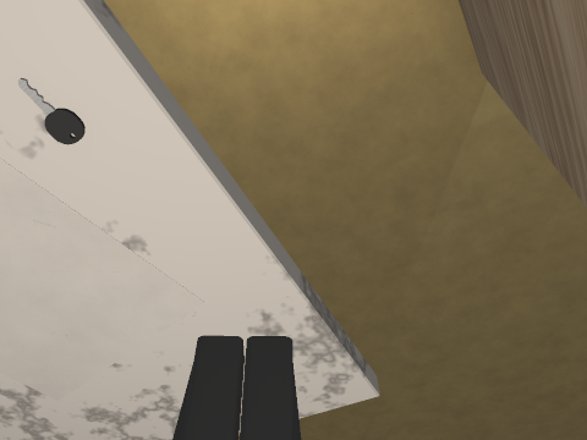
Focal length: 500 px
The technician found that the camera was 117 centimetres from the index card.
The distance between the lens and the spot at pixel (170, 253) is 43 centimetres.
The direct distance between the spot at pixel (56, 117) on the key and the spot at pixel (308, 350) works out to 32 centimetres.
